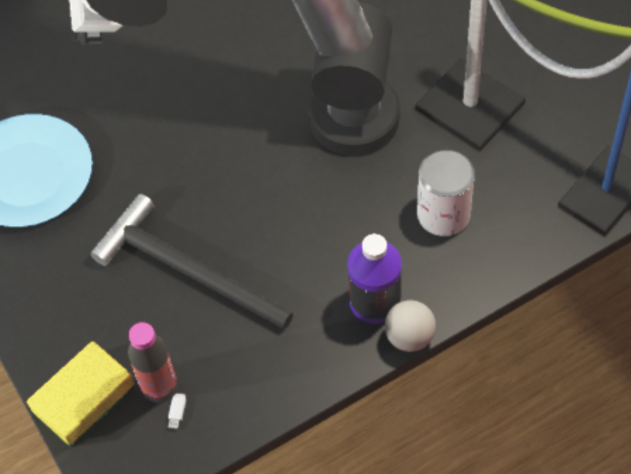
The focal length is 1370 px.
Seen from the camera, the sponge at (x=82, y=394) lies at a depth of 175 centimetres.
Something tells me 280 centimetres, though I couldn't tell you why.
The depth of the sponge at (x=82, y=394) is 175 centimetres.
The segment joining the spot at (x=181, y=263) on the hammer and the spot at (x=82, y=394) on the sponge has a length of 23 centimetres.
